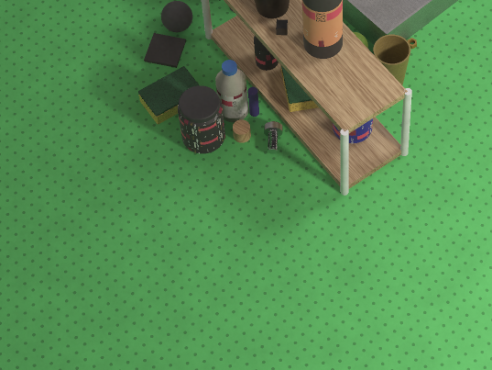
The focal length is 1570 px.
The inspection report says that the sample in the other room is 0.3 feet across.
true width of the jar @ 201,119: 0.3 feet
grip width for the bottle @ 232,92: 0.2 feet
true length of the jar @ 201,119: 0.5 feet
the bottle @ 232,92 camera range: 10.2 feet
